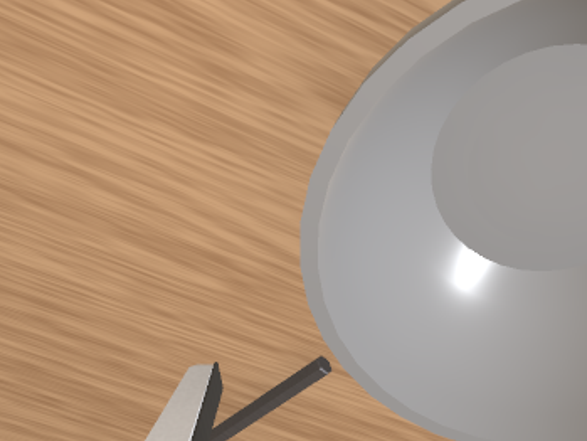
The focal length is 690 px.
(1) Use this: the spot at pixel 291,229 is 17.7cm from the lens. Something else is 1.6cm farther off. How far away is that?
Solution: 19.3cm.
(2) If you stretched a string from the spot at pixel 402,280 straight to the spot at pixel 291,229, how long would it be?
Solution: 3.3cm.
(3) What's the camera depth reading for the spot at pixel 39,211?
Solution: 18.4cm.
